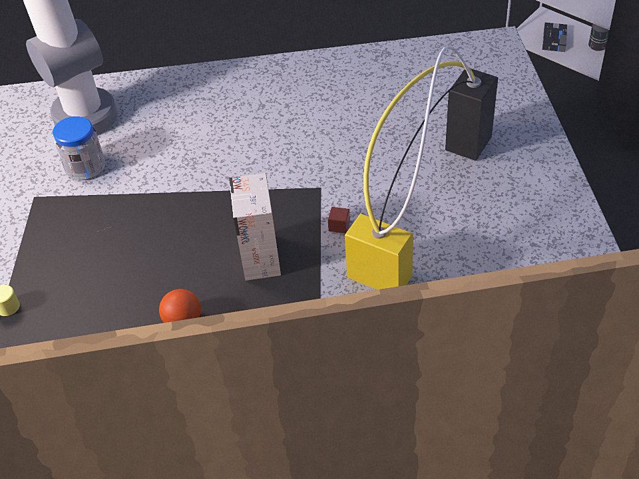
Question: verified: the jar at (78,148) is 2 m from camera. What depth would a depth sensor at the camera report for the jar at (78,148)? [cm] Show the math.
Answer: Depth: about 200.0 cm (as stated)
There's nothing to calculate: the depth is 200.0 cm.
